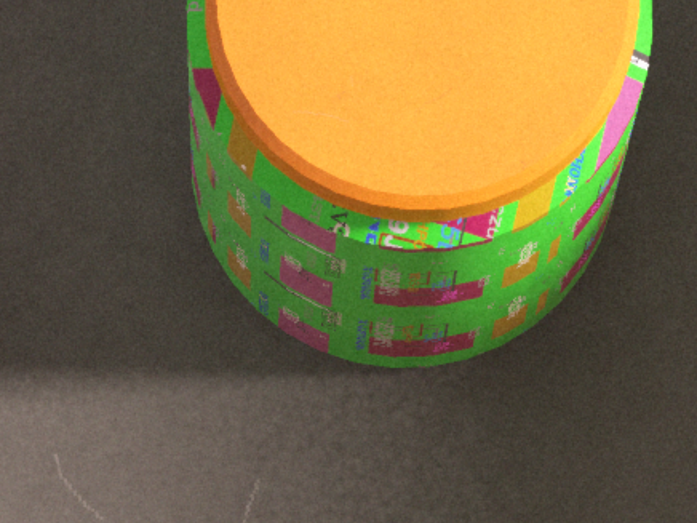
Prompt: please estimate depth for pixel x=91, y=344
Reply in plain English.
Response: Approximately 1.35m.

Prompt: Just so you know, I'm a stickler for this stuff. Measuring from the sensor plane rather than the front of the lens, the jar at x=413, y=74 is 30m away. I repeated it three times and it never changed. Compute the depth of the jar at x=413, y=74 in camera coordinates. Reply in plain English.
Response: About 1.22m, going by the photo. Is 30m a typo?

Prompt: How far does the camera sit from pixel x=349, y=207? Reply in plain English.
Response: Looks like 1.22m.

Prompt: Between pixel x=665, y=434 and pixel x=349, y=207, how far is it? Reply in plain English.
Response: 0.15m or so.

